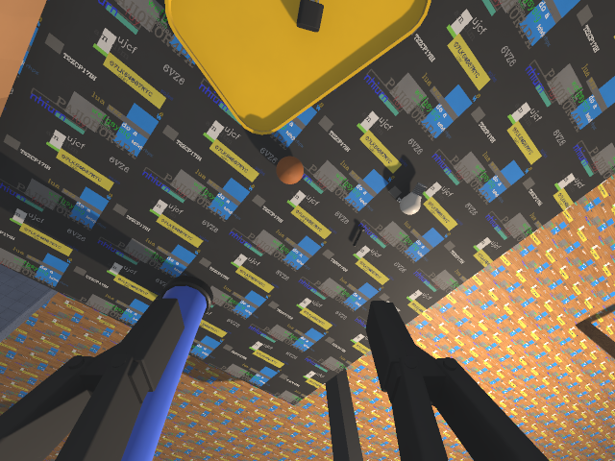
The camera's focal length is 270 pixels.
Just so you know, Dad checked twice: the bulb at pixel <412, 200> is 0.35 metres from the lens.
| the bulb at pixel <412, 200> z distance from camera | 0.35 metres. |
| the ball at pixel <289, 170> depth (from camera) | 0.31 metres. |
